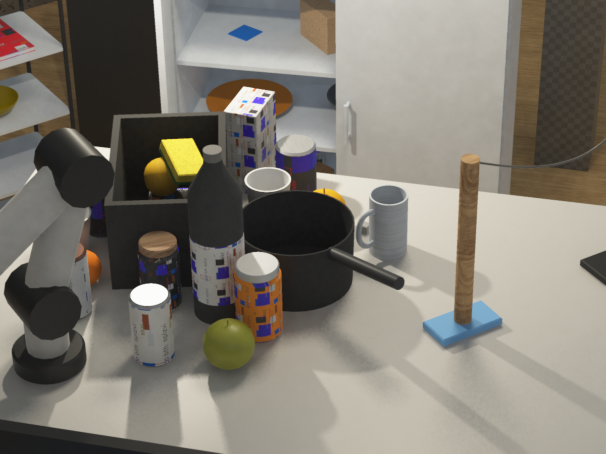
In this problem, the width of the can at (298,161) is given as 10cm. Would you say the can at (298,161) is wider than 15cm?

no

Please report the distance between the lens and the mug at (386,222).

392cm

